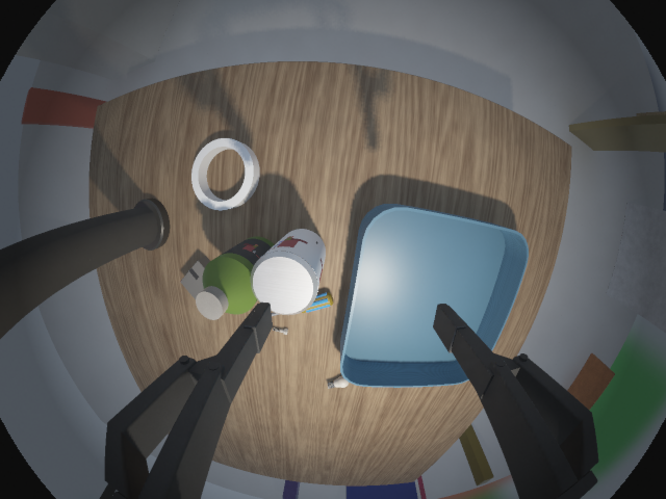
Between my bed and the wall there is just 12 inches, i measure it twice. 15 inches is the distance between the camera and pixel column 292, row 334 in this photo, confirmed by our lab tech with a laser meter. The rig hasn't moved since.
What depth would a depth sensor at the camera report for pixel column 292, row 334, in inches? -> It's 15 inches away.
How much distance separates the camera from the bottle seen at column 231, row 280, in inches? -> It's 8.7 inches away.
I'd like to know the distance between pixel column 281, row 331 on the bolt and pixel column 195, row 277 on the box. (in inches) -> I get 6.7 inches.
